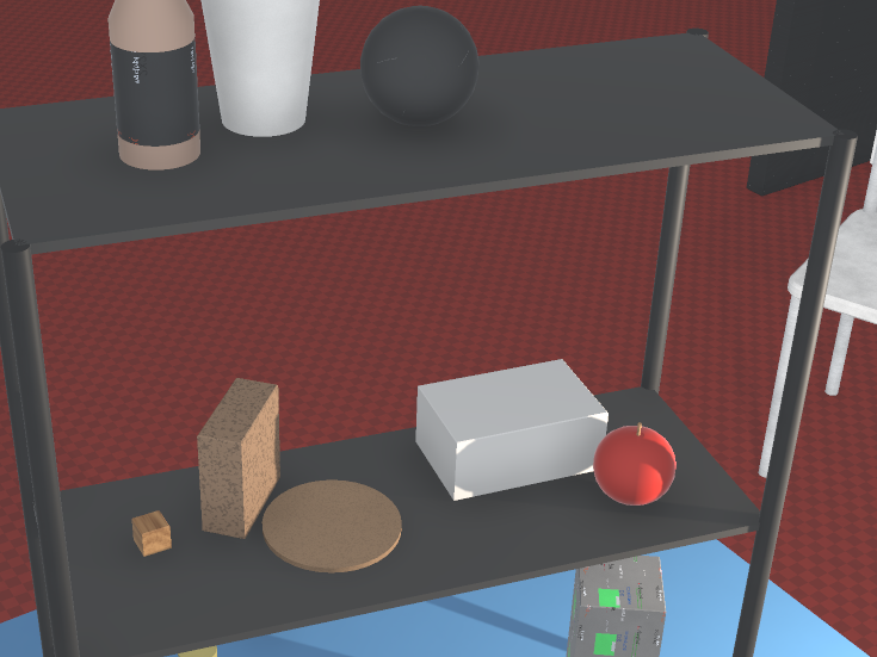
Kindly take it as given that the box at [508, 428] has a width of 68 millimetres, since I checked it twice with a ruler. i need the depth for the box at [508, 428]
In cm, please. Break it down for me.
Physical size = 6.8 cm (your figure)
Edge pixels: (501, 371), (523, 486)
Apparent size = √((523 - 501)² + (486 - 371)²) = 117 px
Focal length ≈ 1490 px
Depth = focal length × physical size / apparent size = 1490 × 6.8 / 117 = 86.6 cm
